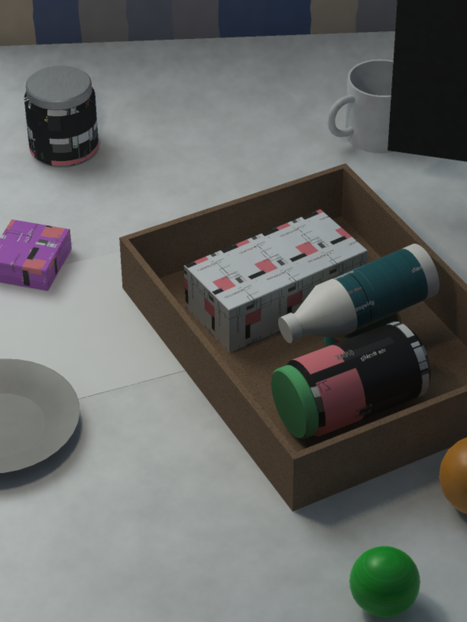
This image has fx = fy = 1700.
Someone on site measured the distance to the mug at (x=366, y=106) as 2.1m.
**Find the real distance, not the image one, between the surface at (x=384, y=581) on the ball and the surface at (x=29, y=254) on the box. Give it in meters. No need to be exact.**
Around 0.6m

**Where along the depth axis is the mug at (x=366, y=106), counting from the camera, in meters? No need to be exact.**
2.1m

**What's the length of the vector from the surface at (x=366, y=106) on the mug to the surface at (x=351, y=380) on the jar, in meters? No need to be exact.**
Around 0.5m

